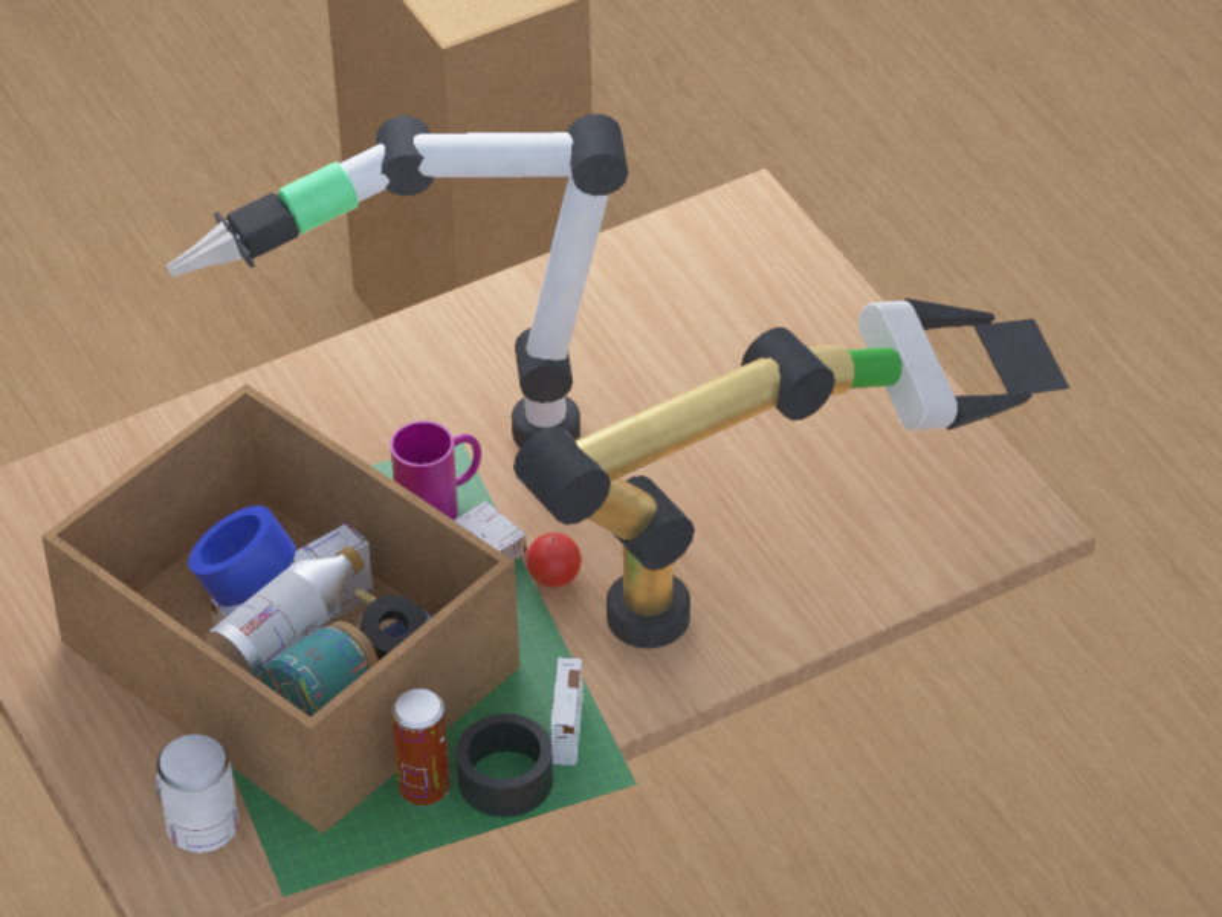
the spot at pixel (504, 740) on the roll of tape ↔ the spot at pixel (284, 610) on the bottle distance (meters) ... 0.27
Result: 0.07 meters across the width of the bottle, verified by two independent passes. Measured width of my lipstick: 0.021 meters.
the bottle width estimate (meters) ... 0.07
